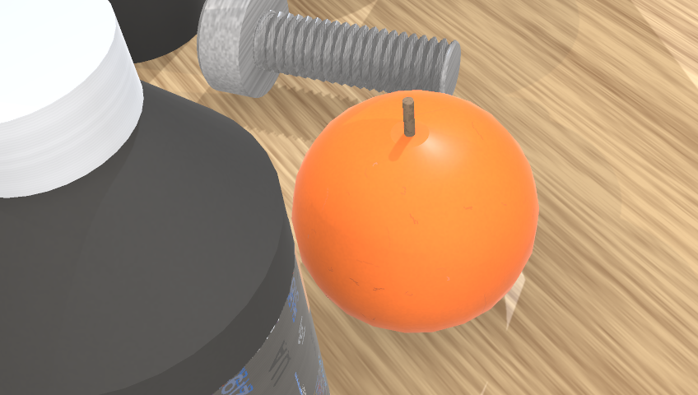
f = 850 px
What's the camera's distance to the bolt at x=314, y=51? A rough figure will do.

26 centimetres.

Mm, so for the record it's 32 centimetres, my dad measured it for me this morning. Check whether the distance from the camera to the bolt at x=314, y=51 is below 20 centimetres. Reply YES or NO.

NO.

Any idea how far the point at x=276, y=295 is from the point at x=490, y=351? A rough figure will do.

12 centimetres.

